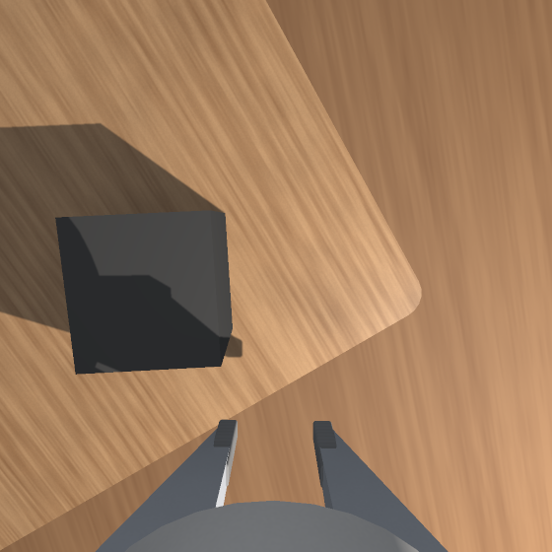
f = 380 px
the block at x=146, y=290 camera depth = 13.9 centimetres
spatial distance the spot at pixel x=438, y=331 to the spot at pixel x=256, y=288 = 9.7 centimetres
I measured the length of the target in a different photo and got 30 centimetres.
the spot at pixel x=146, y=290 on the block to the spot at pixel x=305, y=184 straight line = 9.1 centimetres
